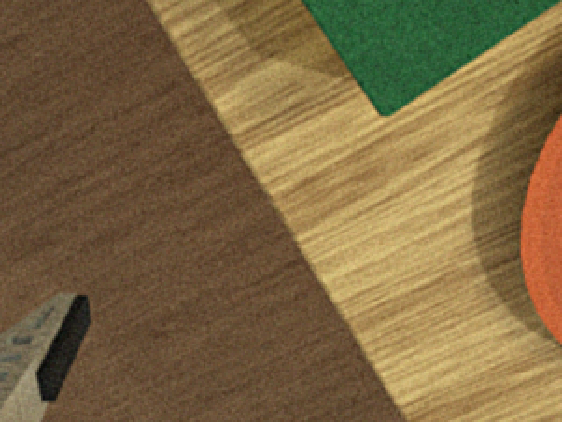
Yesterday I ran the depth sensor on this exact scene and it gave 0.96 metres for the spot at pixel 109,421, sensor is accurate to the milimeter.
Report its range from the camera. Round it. 0.96 metres
